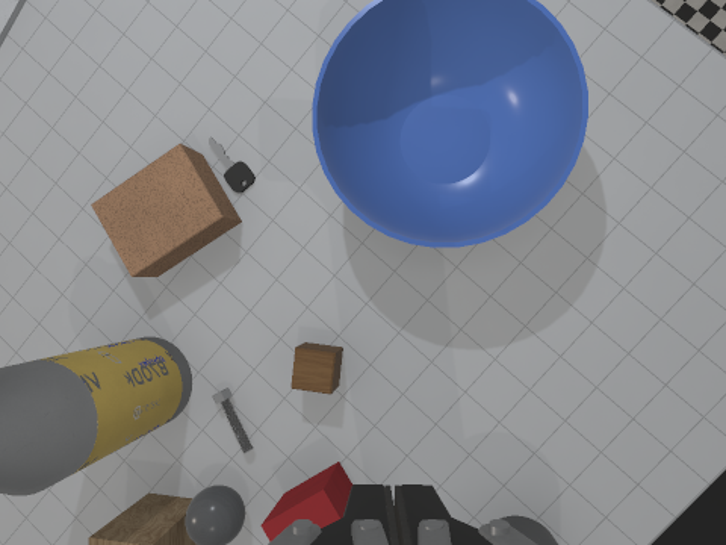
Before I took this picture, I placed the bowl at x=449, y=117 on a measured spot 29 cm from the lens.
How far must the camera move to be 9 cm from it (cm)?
20 cm.

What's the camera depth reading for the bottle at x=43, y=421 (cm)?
20.9 cm.

